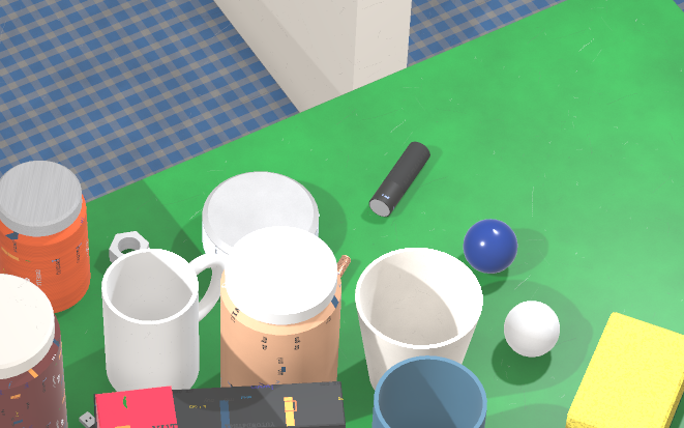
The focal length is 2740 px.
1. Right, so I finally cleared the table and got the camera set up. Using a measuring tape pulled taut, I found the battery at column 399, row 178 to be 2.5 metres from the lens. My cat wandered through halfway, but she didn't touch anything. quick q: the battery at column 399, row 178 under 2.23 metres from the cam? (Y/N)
N
